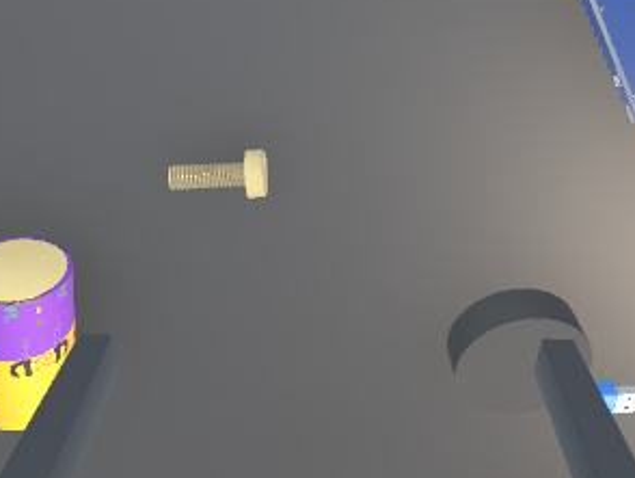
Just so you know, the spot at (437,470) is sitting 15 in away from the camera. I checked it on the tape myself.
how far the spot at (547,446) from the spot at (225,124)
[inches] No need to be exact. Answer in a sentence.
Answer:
The distance from the spot at (547,446) to the spot at (225,124) is 11 in.
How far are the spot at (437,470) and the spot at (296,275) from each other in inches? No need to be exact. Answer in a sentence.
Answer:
In the real scene, the spot at (437,470) and the spot at (296,275) are separated by 7 in, point to point.
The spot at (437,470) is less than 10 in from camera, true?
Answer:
No
